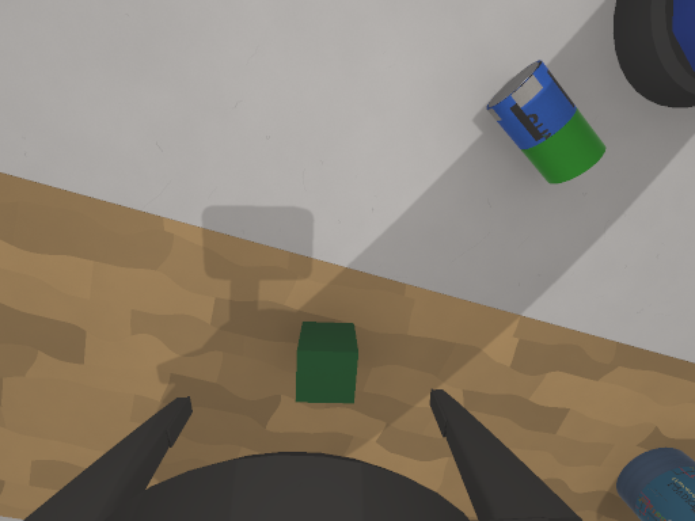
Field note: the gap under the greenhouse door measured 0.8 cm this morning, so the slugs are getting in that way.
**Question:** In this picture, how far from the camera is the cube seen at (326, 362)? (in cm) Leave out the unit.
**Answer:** 15.1

